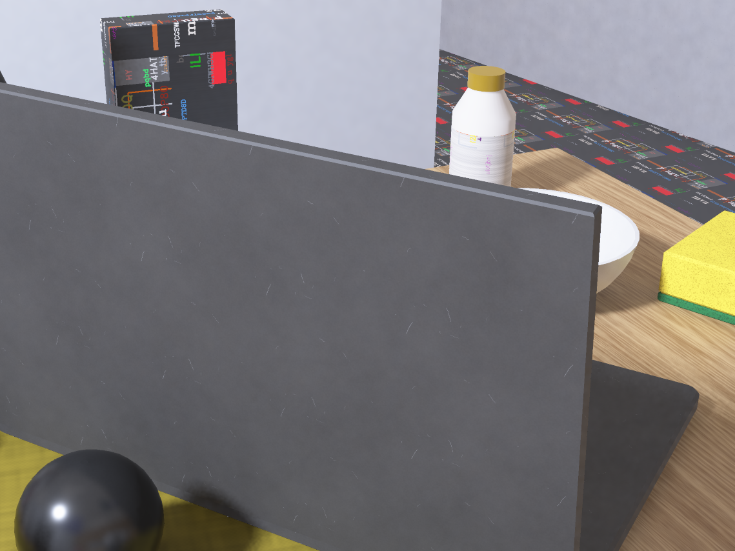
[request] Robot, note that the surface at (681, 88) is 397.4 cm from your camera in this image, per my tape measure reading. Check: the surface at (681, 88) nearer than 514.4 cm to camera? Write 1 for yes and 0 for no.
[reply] 1
